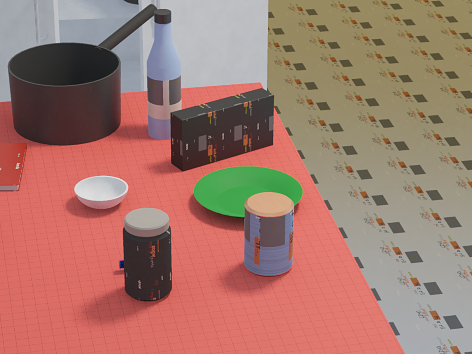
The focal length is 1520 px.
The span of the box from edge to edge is 0.3 feet.
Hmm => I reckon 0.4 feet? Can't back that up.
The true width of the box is 0.3 feet.
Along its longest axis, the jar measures 0.4 feet.
